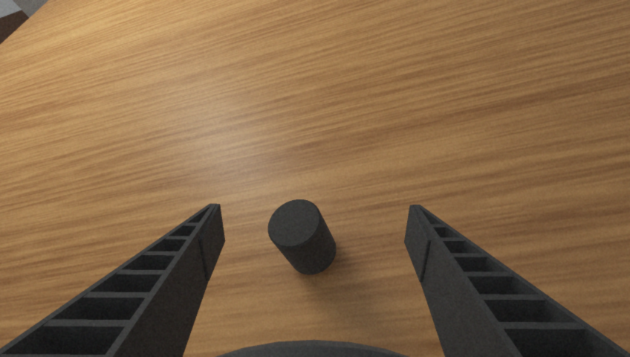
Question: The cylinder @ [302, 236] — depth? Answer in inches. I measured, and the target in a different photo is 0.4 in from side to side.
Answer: 5.6 in

